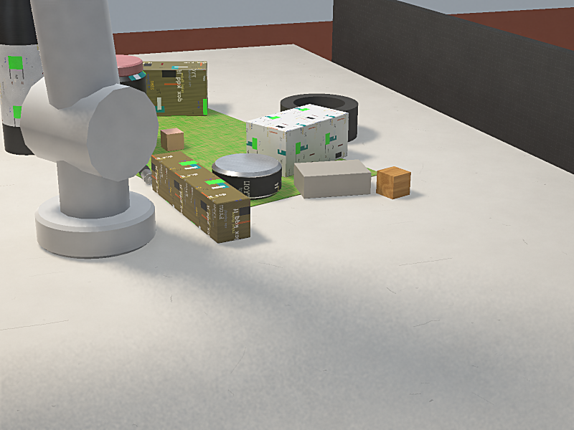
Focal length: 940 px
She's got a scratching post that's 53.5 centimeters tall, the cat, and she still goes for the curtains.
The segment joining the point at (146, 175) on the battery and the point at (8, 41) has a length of 26.7 centimeters.
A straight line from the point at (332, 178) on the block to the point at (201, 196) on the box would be 18.7 centimeters long.
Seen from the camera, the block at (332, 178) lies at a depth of 112.3 centimeters.
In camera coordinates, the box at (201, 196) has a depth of 100.8 centimeters.
